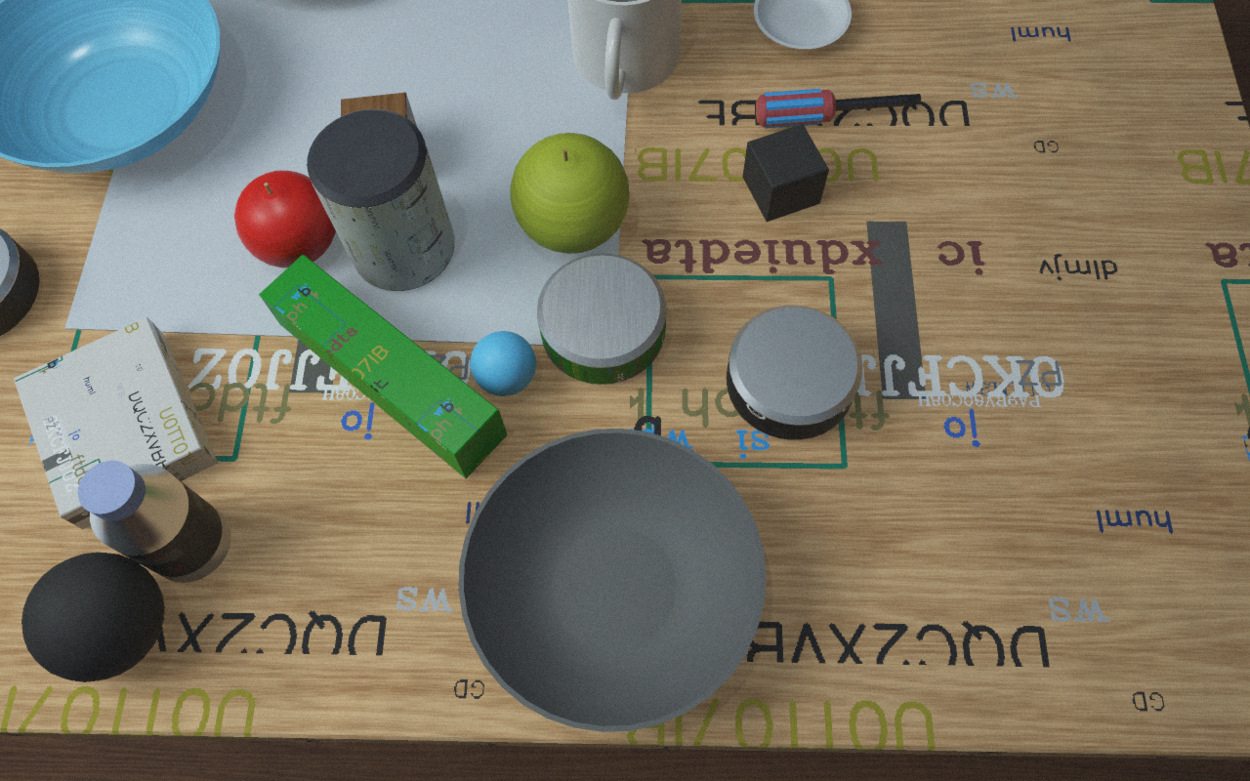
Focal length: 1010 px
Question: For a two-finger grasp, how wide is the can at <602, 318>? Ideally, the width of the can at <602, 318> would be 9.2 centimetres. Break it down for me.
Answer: Distance from the camera ≈ 65.9 cm
Endpoints: (537, 319), (665, 319)
Span in pixels = 665 - 537 = 128 px
Physical span = distance from the camera * span in pixels / focal length = 65.9 * 128 / 1010 = 8.4 cm
